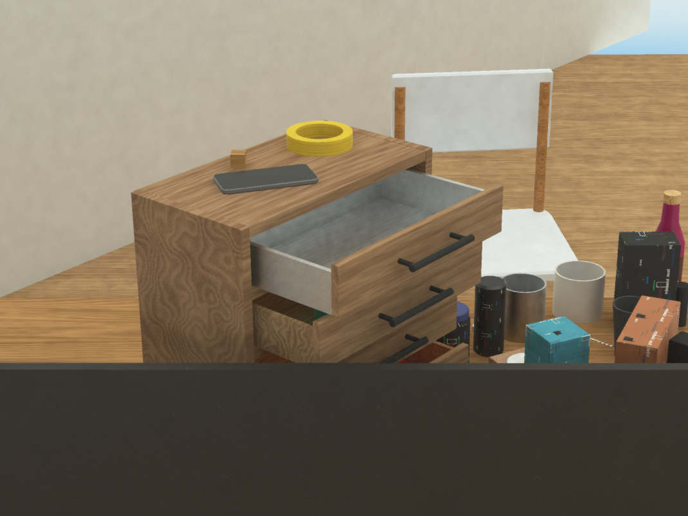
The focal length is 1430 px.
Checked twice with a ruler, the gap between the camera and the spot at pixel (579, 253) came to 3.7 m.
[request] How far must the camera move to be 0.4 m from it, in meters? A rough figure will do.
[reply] 3.3 m.
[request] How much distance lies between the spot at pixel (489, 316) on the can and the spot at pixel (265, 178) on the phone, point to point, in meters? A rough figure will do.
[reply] Approx. 0.4 m.
